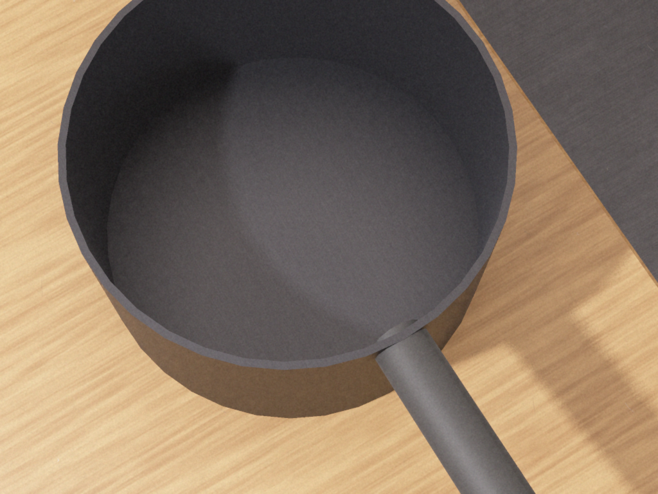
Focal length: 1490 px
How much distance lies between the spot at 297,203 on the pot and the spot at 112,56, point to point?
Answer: 109 millimetres
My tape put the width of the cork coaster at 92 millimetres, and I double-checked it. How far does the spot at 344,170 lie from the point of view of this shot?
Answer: 647 millimetres
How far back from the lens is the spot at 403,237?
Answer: 637 millimetres
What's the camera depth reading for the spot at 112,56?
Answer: 580 millimetres
